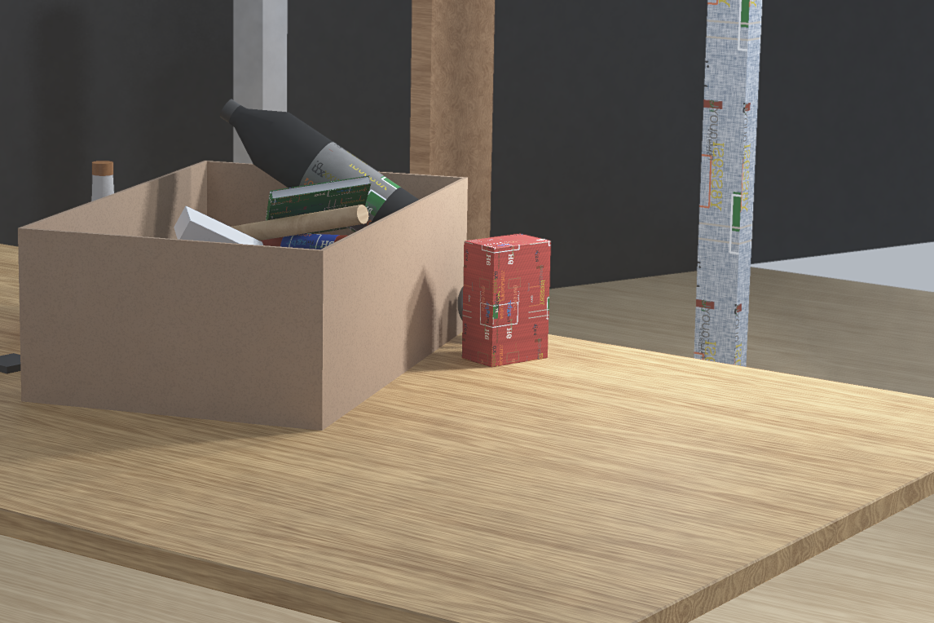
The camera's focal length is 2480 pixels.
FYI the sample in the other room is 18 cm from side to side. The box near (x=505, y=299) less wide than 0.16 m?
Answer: yes
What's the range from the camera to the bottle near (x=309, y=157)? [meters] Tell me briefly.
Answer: 3.41 m from the camera.
